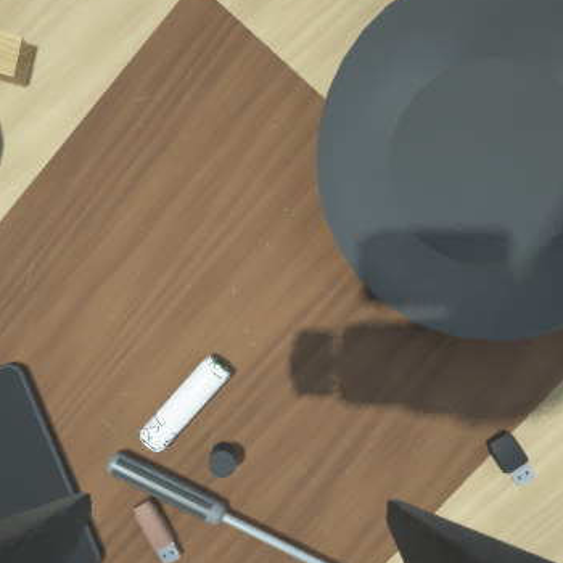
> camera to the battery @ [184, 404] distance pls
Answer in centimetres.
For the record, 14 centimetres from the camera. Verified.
14 cm.
